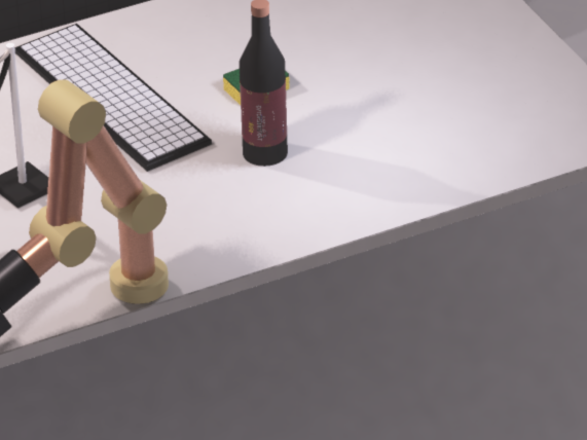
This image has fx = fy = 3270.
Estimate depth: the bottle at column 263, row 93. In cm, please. roughly 536 cm
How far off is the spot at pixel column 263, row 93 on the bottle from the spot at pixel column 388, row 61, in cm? roughly 40 cm
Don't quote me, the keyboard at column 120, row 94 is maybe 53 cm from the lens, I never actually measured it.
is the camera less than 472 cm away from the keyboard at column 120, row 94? no
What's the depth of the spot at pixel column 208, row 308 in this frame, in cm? roughly 616 cm
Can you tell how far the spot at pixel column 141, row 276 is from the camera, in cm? roughly 516 cm
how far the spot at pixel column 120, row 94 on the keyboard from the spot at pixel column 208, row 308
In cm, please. roughly 69 cm
